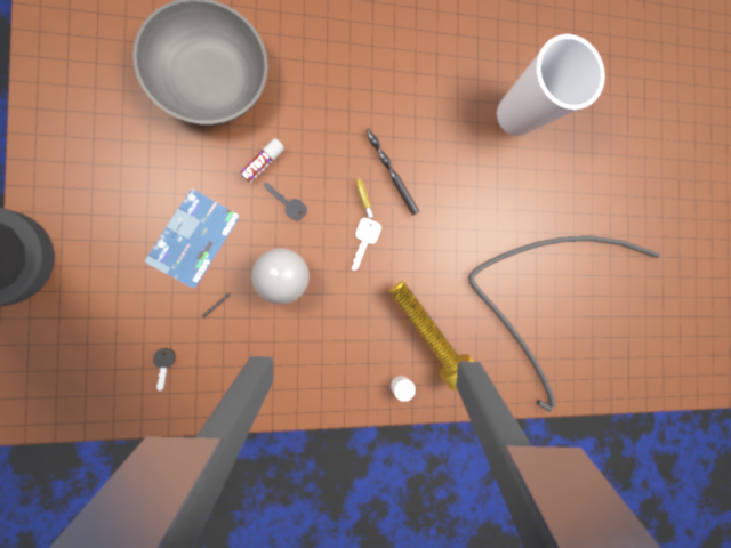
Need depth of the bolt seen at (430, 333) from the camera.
0.377 m
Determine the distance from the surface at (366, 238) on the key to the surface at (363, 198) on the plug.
0.042 m
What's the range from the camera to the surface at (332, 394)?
0.385 m
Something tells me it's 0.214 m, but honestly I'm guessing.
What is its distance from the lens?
0.385 m
